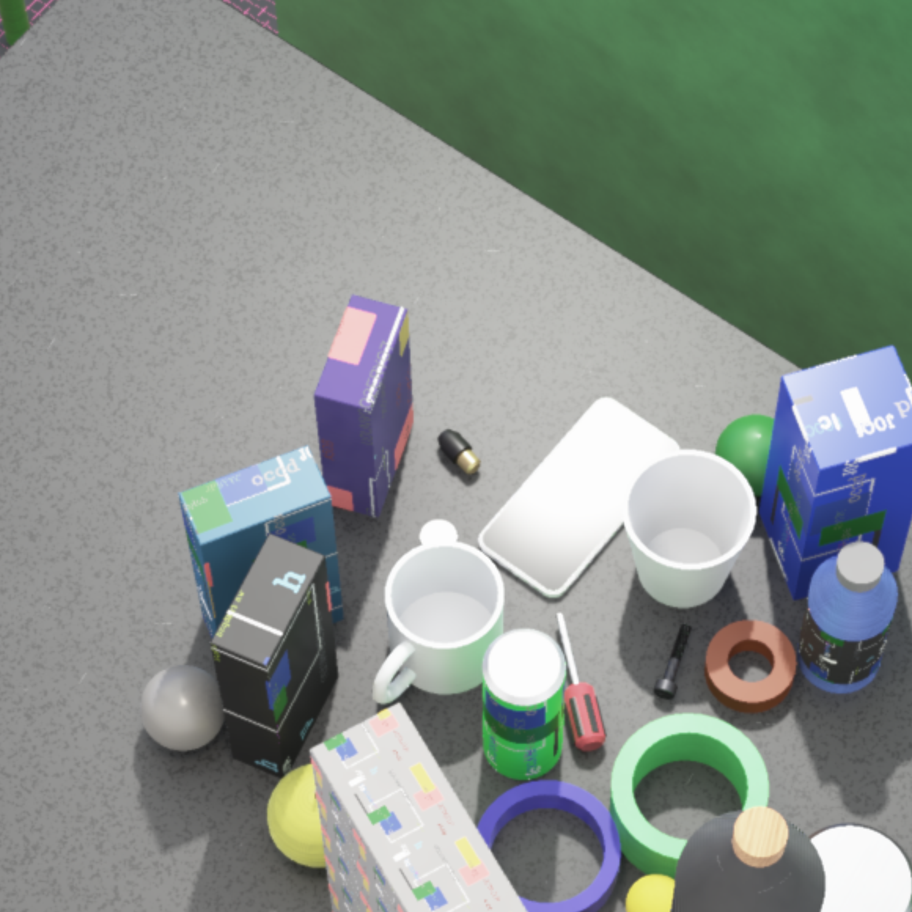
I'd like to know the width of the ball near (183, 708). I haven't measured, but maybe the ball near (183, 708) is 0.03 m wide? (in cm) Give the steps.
Distance from the camera ≈ 207.2 cm
Opposite edges: (142, 715), (221, 700)
Span in the image = √((221 − 142)² + (715 − 700)²) = 80 px
Focal length ≈ 3150 px
Physical span = distance from the camera × span in the image / focal length = 207.2 × 80 / 3150 = 5.3 cm
